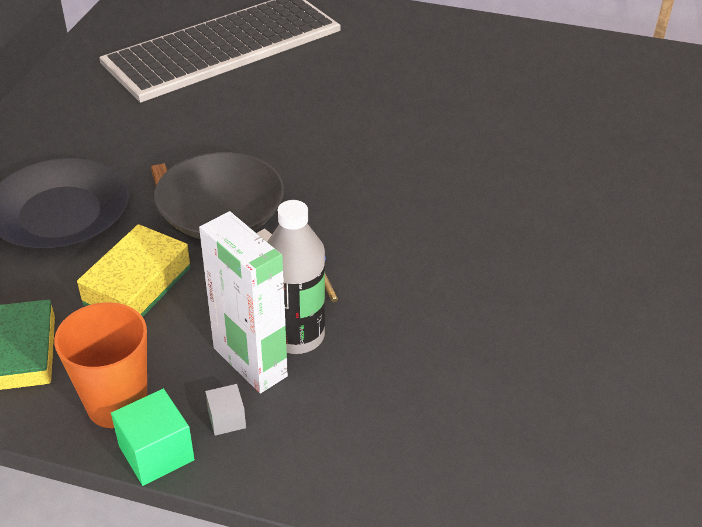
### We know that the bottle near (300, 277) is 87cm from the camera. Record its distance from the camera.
87cm

